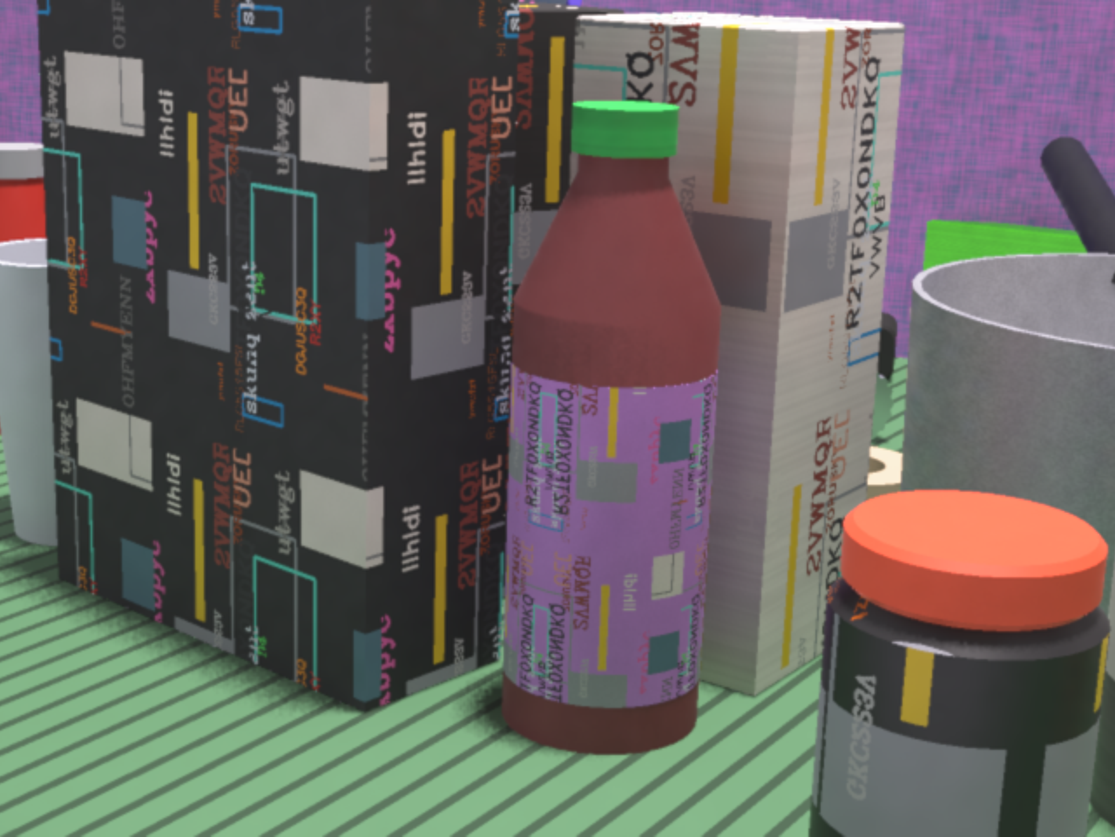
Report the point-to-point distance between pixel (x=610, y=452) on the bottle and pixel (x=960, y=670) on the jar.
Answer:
14 cm.
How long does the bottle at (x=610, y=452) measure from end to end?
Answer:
18.8 cm.
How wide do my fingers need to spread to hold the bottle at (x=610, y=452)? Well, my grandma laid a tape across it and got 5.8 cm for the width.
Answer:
5.8 cm.
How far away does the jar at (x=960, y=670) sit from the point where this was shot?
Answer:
39.2 cm.
